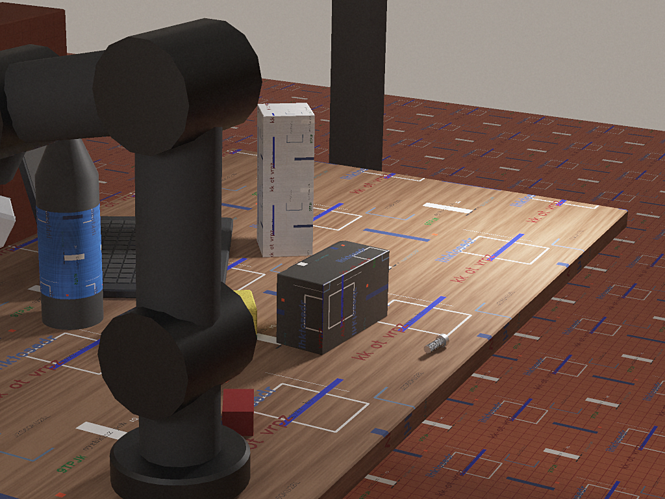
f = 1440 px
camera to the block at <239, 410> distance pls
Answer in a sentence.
The block at <239, 410> sits 1.49 meters from the camera.
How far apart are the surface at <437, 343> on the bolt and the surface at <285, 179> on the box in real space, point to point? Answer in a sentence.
A string stretched from the surface at <437, 343> on the bolt to the surface at <285, 179> on the box would measure 0.4 meters.
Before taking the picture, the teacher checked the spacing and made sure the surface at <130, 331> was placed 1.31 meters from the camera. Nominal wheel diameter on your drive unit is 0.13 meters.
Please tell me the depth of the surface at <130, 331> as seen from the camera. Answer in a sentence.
Relative to the camera, the surface at <130, 331> sits at a depth of 1.31 meters.
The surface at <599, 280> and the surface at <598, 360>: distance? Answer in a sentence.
The 3D distance between the surface at <599, 280> and the surface at <598, 360> comes to 0.62 meters.
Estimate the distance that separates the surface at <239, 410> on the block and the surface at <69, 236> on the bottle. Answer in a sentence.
As the crow flies, the surface at <239, 410> on the block to the surface at <69, 236> on the bottle is 0.37 meters.
